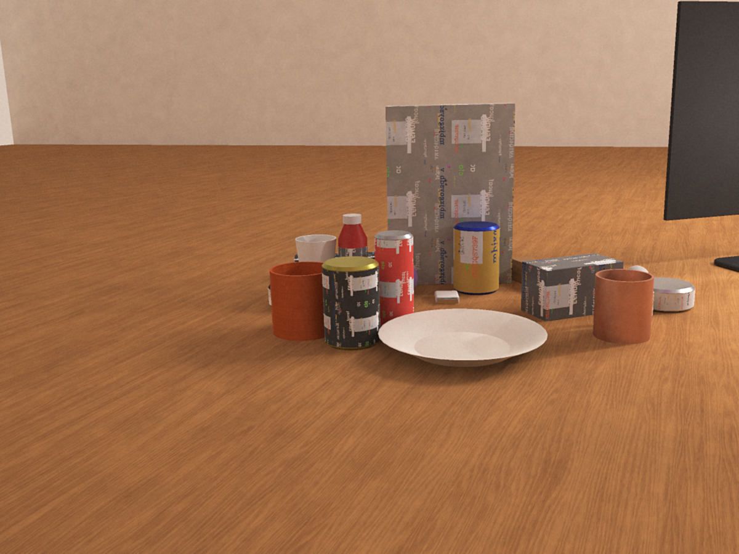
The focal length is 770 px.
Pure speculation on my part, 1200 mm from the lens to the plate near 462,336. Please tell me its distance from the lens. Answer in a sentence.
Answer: The distance from the camera to the plate near 462,336 is 1021 mm.
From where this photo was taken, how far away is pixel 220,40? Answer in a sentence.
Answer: Measured from the camera, pixel 220,40 is 4984 mm away.
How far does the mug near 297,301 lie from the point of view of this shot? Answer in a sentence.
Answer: The range from the camera to the mug near 297,301 is 1020 mm.
